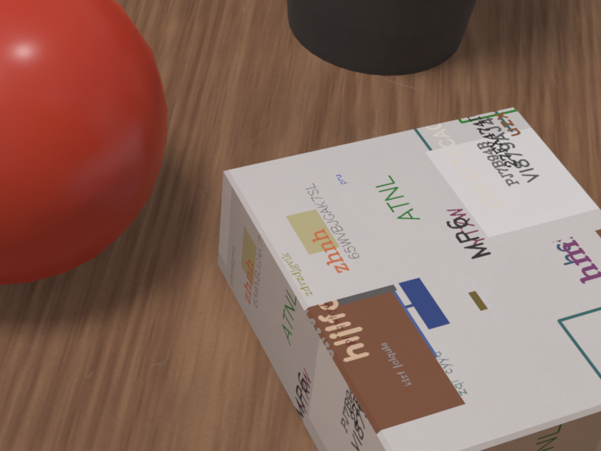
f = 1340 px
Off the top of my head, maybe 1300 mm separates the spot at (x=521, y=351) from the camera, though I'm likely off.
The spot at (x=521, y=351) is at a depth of 248 mm.
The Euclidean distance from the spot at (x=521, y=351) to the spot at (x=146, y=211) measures 101 mm.
